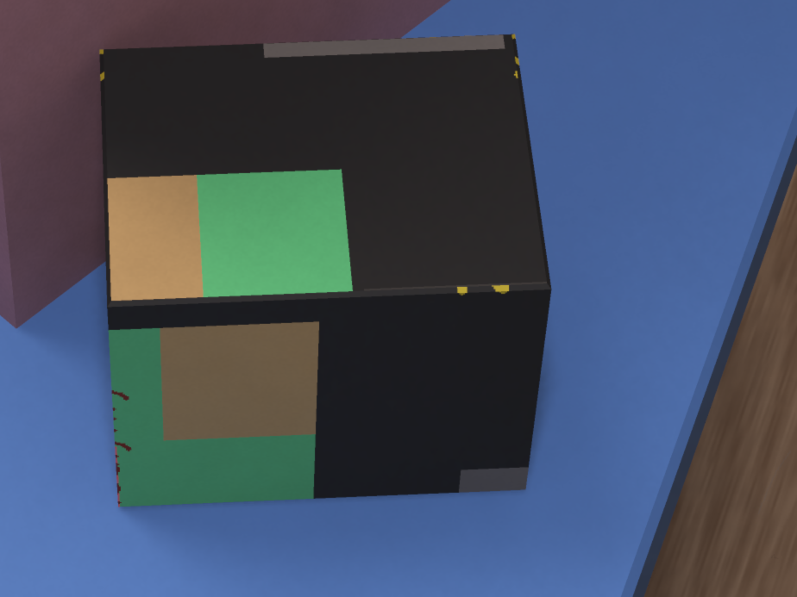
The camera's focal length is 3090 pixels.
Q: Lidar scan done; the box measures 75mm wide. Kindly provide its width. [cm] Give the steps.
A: Physical span ≈ 7.5 cm (as stated)
No estimate is needed, so the answer is 7.5 cm.
